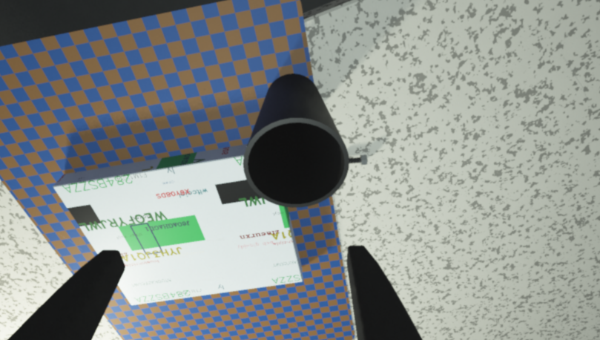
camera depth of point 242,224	14.8 in
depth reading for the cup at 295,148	11.9 in
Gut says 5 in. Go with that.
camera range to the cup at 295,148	11.9 in
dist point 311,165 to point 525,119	8.6 in
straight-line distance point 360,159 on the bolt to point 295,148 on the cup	3.3 in
